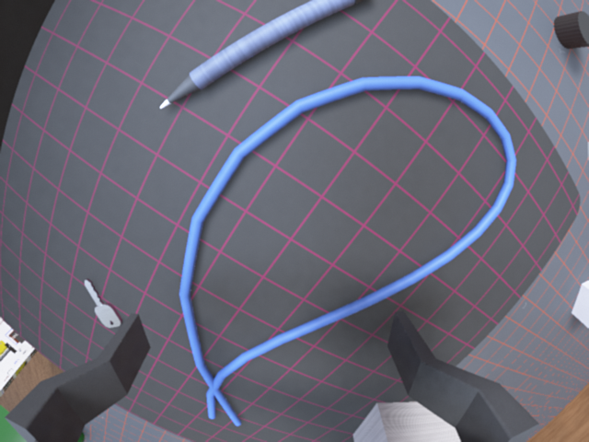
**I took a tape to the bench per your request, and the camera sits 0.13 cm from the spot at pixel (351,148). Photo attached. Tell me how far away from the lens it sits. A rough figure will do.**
I think there's been a mix-up: it looks like 0.13 m, not 0.13 cm.

